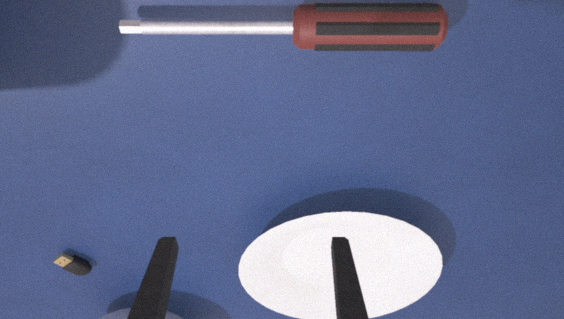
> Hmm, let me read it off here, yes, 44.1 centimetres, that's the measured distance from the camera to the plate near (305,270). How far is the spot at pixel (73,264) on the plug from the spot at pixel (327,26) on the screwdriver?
35.3 centimetres
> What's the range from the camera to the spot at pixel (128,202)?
37.8 centimetres
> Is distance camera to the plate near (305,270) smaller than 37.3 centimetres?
no
